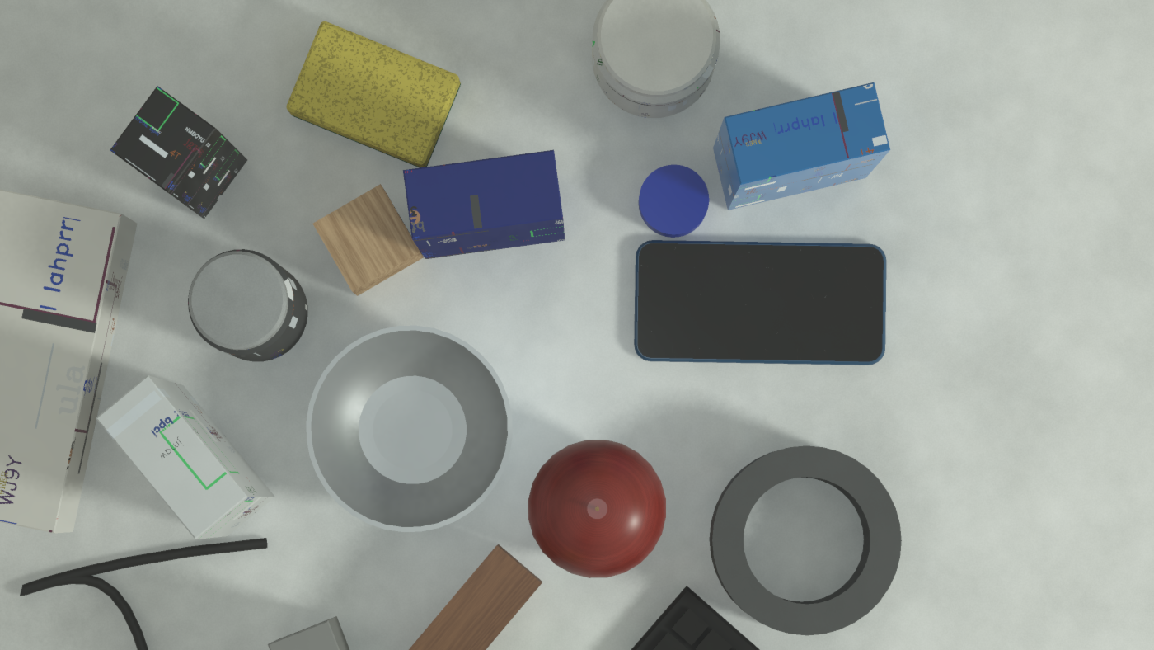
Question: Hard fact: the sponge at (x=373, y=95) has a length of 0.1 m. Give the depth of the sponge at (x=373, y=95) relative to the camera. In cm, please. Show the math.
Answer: True span ≈ 10.0 cm (as stated)
Endpoints: (302, 66), (443, 123)
Span in the image = √((443 − 302)² + (123 − 66)²) = 152 px
Focal length ≈ 3310 px
Distance from the camera = focal length × true span / span in the image = 3310 × 10.0 / 152 = 217.8 cm
